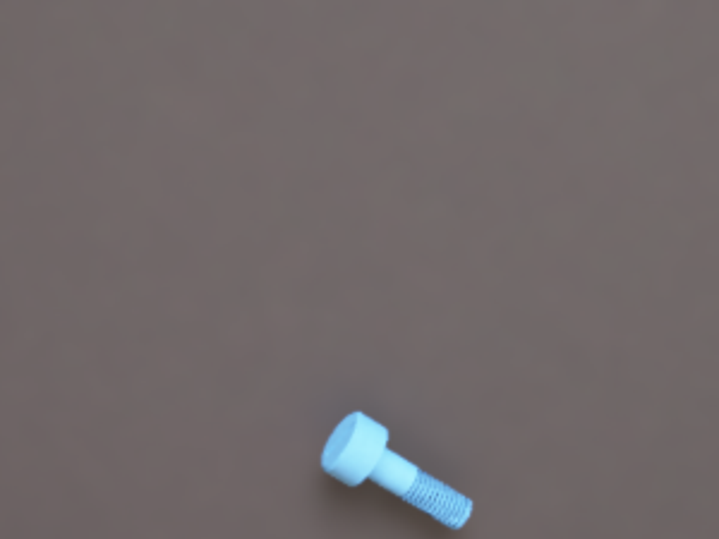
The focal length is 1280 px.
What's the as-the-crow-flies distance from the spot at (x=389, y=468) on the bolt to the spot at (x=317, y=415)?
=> 1.6 centimeters
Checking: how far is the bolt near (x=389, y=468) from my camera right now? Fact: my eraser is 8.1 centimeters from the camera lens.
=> 21.3 centimeters
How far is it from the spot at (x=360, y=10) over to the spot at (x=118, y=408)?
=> 8 centimeters
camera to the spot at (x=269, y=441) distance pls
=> 22.1 centimeters
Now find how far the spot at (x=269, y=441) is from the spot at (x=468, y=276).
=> 4.6 centimeters
